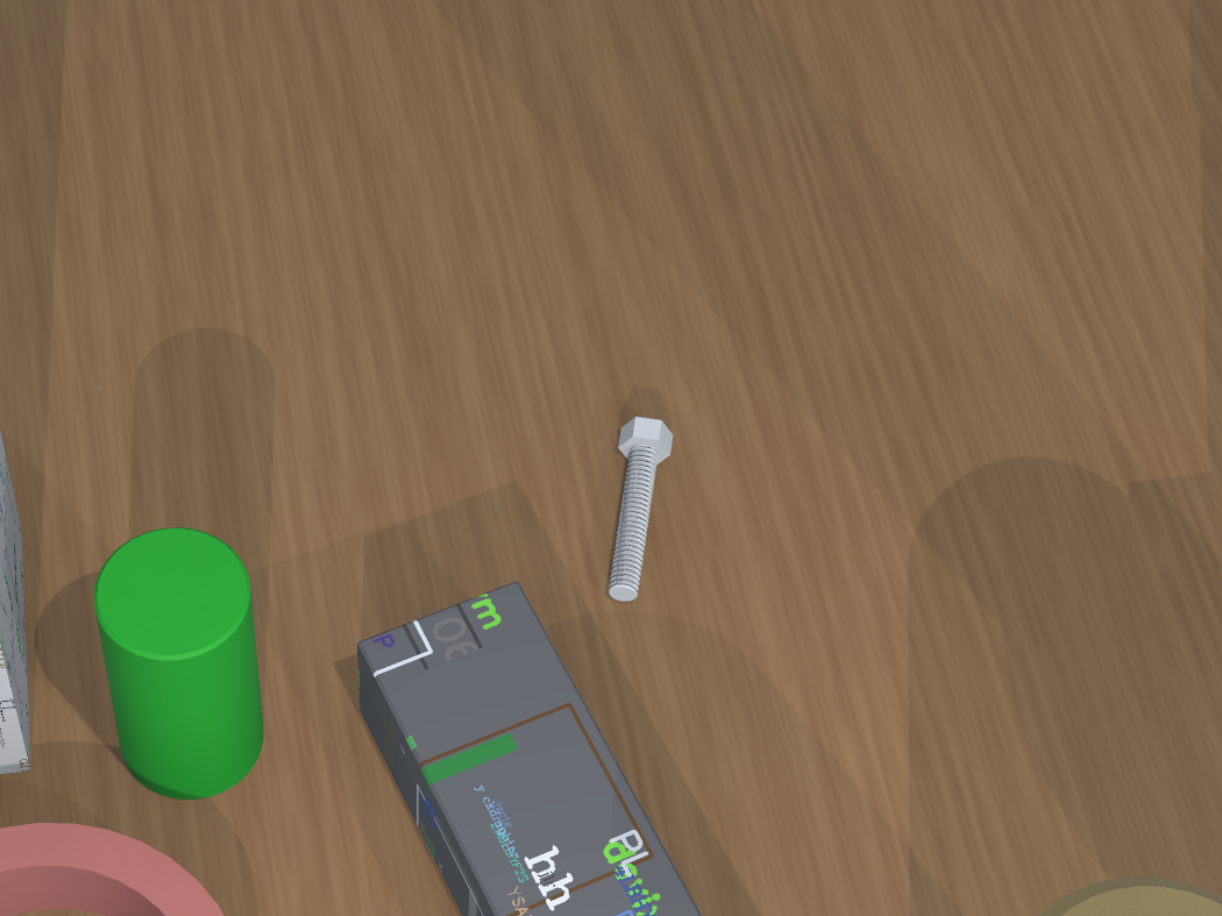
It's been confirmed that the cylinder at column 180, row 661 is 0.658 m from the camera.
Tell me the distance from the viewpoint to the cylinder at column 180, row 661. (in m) 0.658 m.
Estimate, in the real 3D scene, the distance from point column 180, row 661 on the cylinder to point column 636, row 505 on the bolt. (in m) 0.153 m.
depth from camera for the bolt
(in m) 0.76 m.
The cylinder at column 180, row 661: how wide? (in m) 0.036 m.
